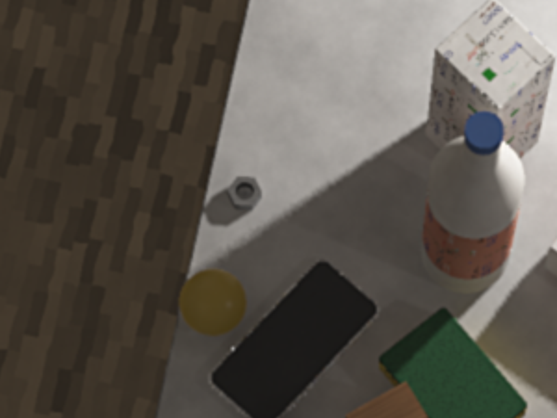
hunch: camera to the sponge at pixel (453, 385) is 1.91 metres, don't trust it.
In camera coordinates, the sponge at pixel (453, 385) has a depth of 2.57 metres.
